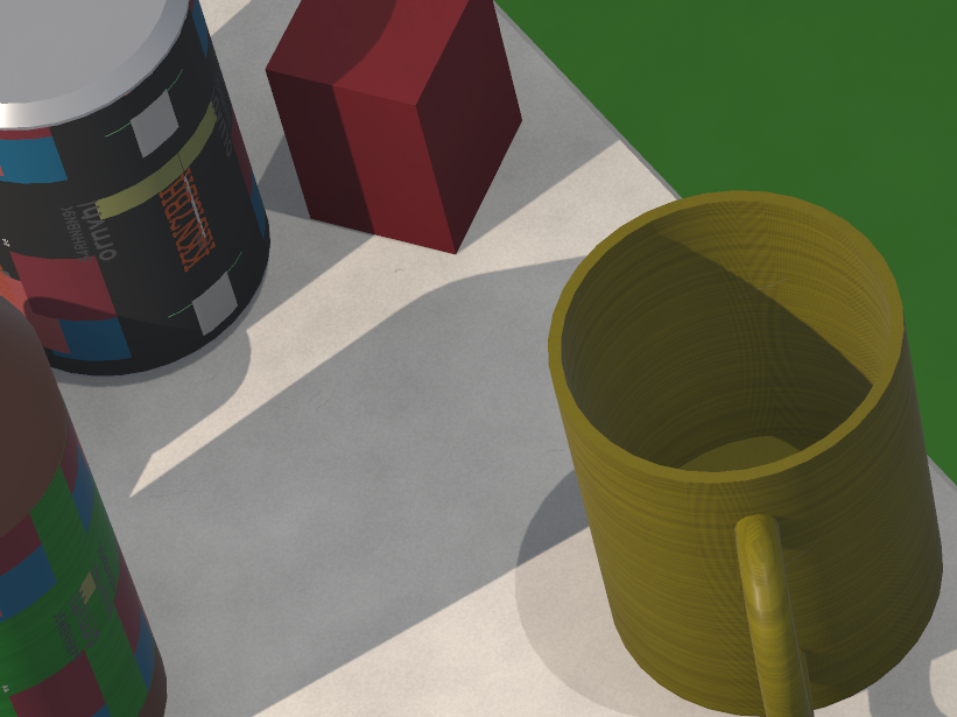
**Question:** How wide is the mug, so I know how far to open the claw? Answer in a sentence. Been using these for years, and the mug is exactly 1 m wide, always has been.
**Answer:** 1 m can't be right. It looks like about 0.08 m.

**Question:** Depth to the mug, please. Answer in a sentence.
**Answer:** It's 1.35 m away.

